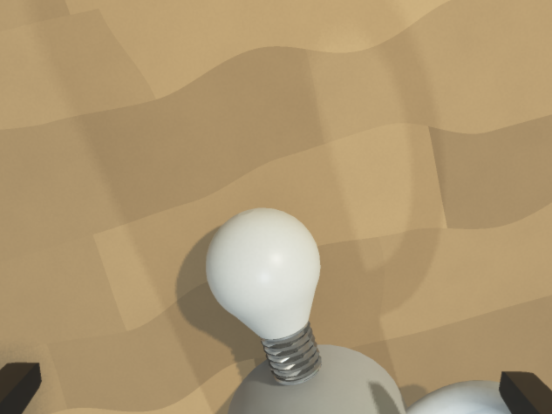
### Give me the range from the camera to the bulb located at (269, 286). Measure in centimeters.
13cm.

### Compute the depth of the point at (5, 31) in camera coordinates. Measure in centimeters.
15cm.

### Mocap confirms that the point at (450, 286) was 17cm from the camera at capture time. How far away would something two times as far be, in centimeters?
34cm.

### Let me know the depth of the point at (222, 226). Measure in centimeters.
14cm.

